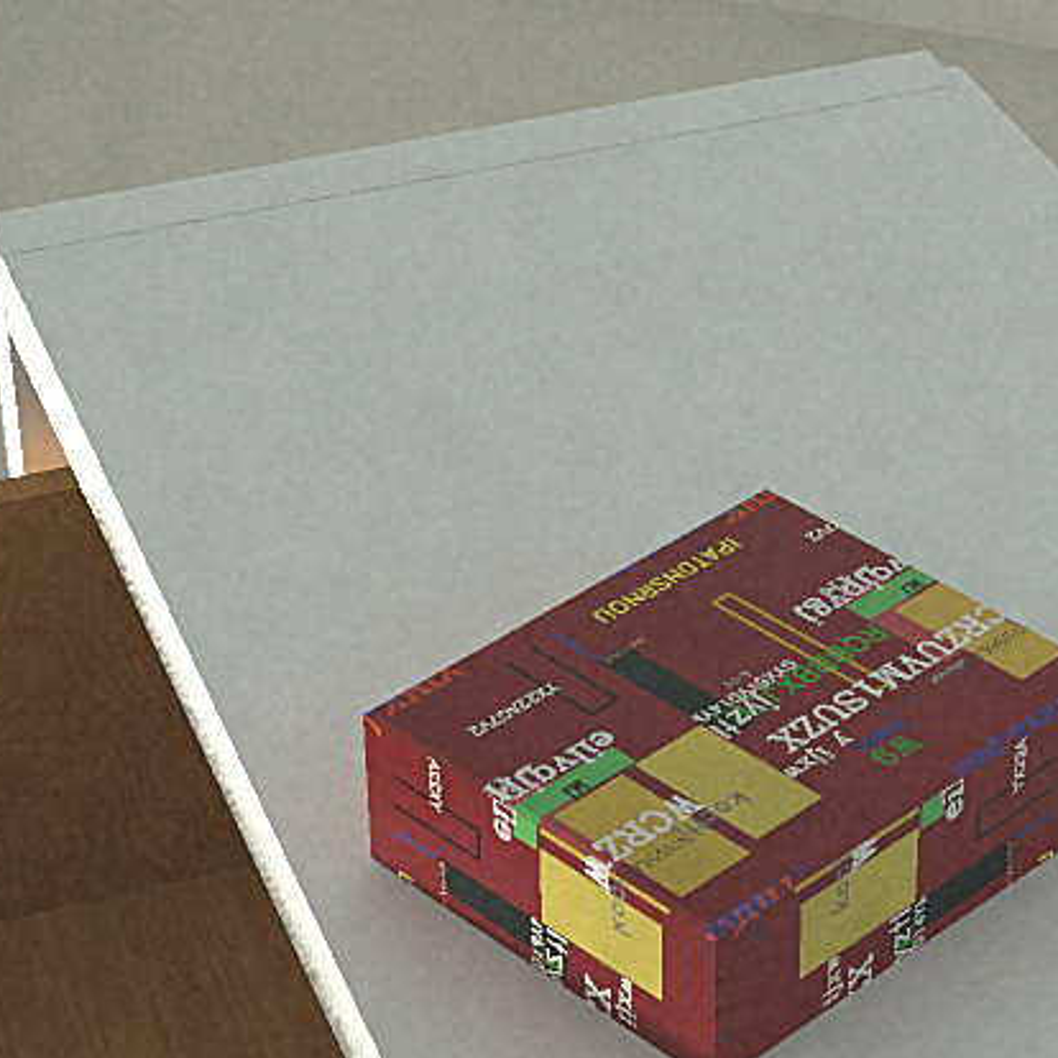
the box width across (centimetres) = 9
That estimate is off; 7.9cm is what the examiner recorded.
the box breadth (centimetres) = 7.9
